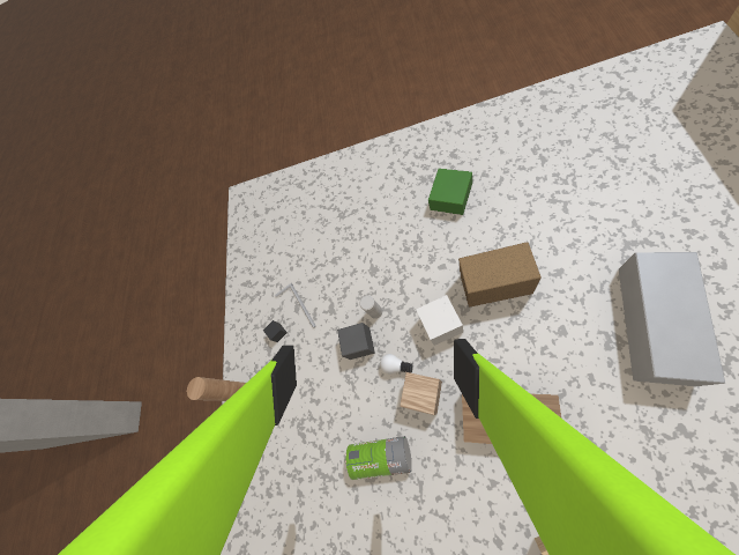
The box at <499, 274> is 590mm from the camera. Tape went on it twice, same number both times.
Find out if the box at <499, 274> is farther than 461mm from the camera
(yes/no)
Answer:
yes
